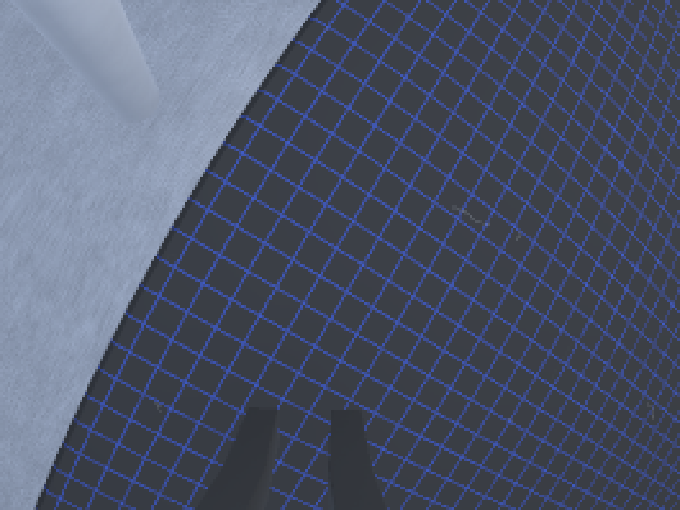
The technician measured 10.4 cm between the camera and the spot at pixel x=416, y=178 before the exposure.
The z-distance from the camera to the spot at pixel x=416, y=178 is 10.4 cm.
